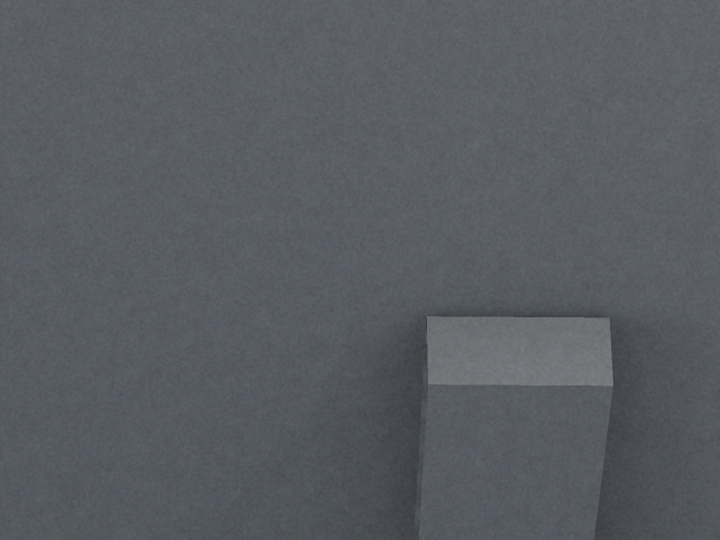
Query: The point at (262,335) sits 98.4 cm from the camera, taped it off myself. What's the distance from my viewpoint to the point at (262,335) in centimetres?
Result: 98.4 cm from the camera.
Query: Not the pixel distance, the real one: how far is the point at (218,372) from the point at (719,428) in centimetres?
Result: 12.6 cm
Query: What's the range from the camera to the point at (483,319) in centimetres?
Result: 97.6 cm.
